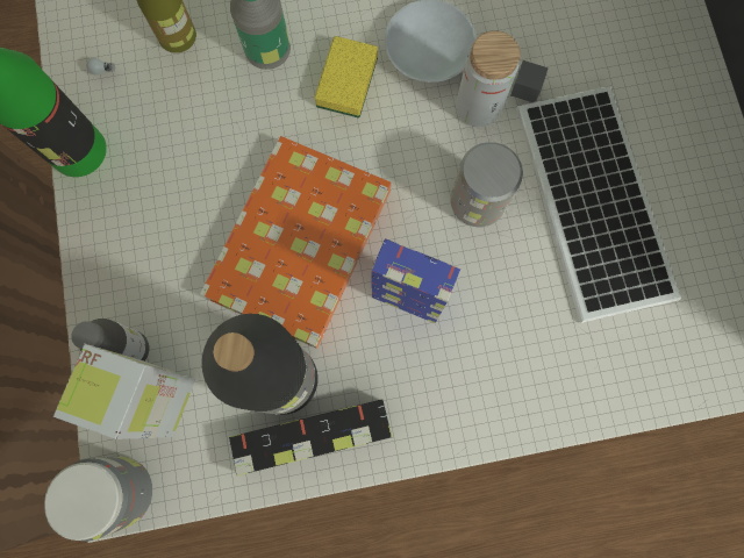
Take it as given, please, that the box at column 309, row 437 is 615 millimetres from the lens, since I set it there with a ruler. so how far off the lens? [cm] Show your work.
Depth = 61.5 cm, as given
Answer: 61.5 cm
